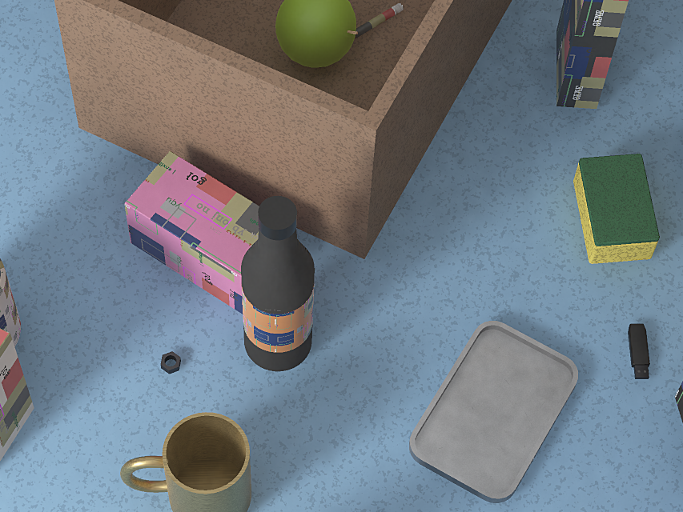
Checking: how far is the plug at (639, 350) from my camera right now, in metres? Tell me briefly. Estimated at 1.5 m.
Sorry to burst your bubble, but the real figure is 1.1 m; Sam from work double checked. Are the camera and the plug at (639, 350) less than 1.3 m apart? Yes.
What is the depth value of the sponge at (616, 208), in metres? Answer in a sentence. The camera is 1.1 m from the sponge at (616, 208).
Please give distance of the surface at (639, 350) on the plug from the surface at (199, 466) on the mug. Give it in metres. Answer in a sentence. I get 0.3 m.
